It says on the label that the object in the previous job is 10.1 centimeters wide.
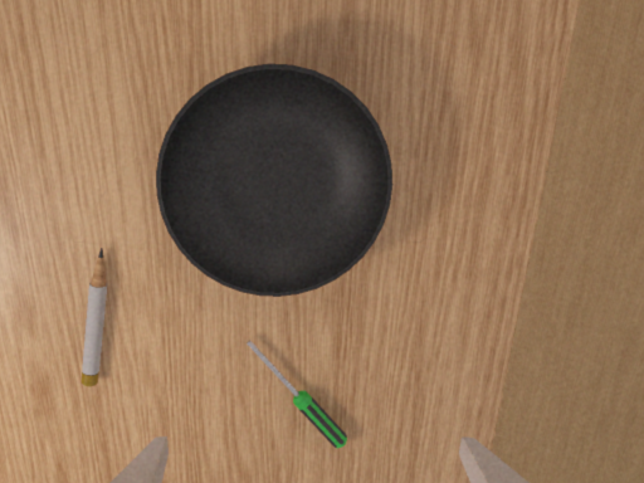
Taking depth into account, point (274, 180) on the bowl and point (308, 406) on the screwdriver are 18.9 centimeters apart.
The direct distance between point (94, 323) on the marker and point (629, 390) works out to 127 centimeters.
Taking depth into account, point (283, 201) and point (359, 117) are 8.1 centimeters apart.
